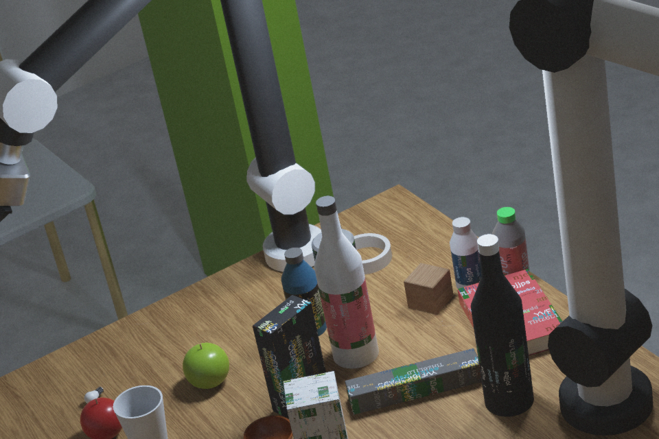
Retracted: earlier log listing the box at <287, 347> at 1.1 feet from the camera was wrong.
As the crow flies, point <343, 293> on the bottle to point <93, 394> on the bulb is 1.5 feet.
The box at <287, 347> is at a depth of 7.9 feet.
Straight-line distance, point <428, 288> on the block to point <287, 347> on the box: 1 foot.
